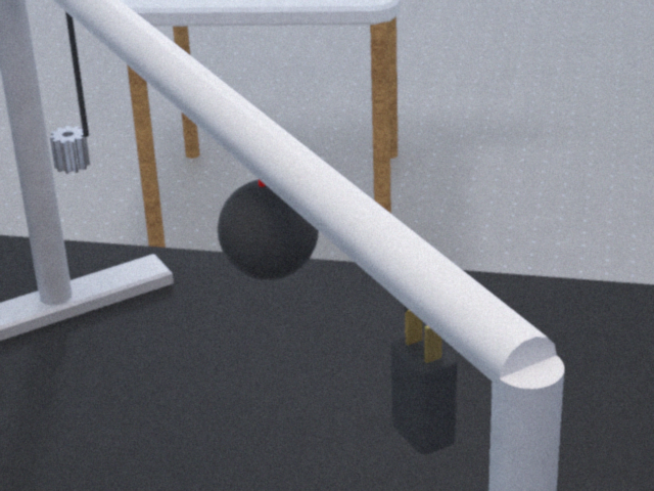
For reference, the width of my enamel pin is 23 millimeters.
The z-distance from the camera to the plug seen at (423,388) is 495 millimeters.
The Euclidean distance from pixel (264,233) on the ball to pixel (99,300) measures 410 millimeters.
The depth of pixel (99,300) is 958 millimeters.
